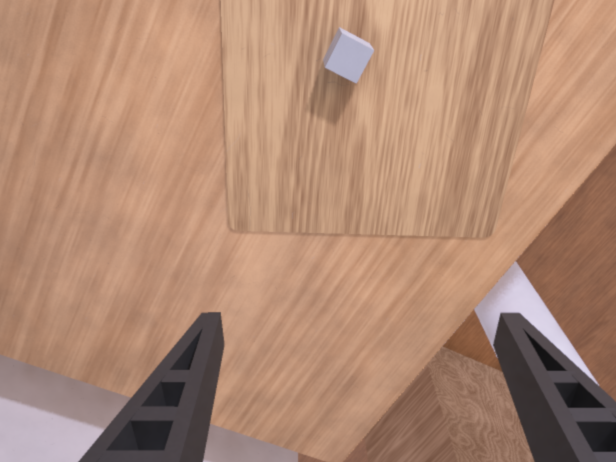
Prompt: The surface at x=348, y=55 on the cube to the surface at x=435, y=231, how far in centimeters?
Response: 17 cm.

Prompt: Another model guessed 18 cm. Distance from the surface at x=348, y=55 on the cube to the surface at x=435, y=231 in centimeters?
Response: 17 cm.

